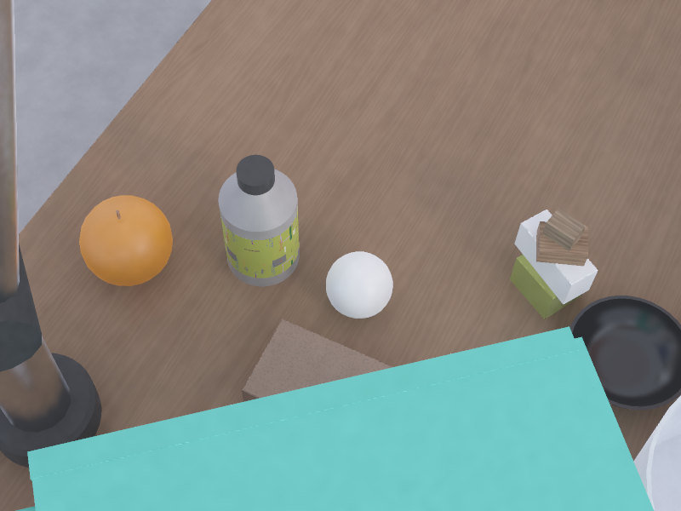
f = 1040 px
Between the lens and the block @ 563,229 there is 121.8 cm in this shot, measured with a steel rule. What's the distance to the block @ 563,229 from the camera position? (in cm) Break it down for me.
Distance from the camera ≈ 121.8 cm (your figure)
There's nothing to calculate: the depth is 121.8 cm.
